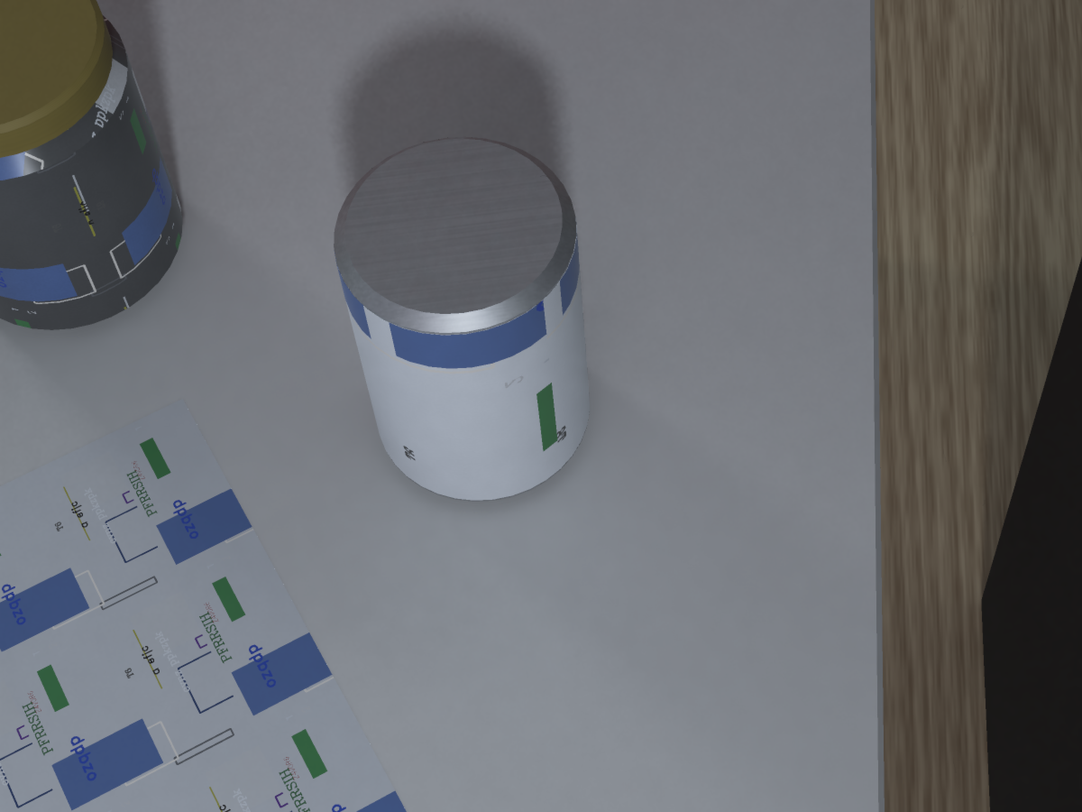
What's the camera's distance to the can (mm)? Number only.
577
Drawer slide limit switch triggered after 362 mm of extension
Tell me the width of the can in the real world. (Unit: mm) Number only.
72
